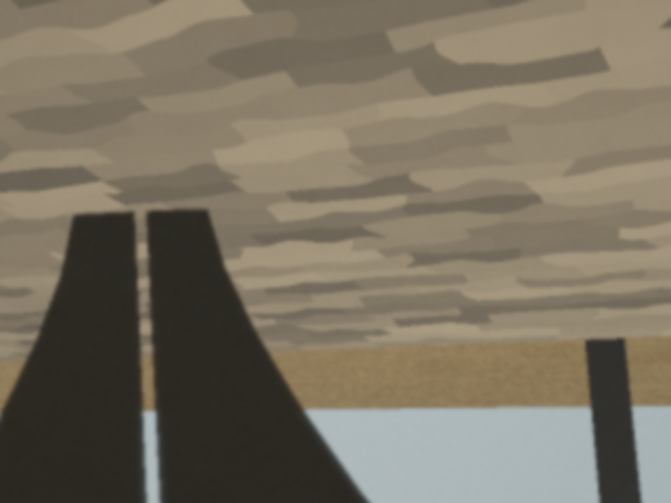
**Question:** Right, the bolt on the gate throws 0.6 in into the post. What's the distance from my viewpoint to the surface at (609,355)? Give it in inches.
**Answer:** ~90.2 in.

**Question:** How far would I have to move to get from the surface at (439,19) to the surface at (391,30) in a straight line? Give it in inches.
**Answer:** ~0.5 in.

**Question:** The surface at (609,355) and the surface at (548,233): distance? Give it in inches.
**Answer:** ~75.4 in.

